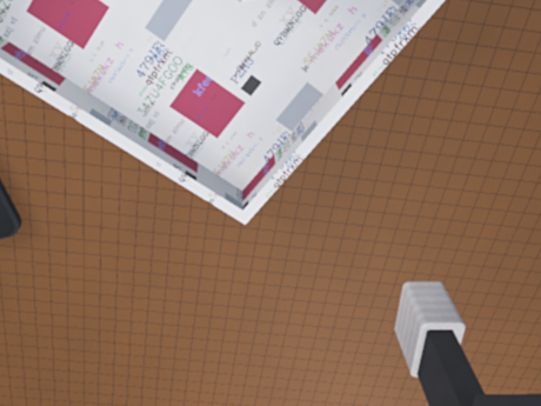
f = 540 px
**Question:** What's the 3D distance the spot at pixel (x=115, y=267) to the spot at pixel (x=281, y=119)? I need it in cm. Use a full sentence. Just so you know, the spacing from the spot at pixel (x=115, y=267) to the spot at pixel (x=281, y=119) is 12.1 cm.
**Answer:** As the crow flies, the spot at pixel (x=115, y=267) to the spot at pixel (x=281, y=119) is 12.1 cm.

